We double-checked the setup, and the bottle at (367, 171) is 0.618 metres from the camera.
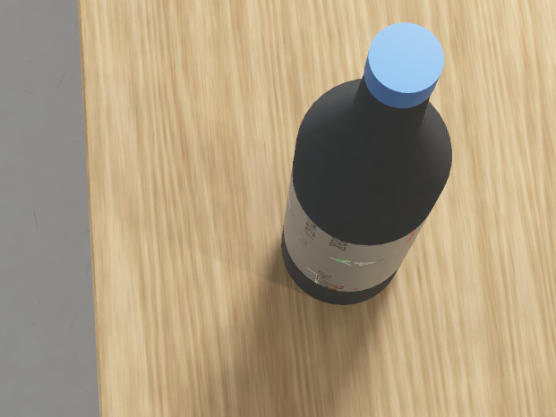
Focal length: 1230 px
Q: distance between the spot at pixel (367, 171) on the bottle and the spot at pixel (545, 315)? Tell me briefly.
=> I get 0.291 metres.
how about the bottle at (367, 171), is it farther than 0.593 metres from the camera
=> yes
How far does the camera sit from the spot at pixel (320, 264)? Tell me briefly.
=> 0.76 metres.
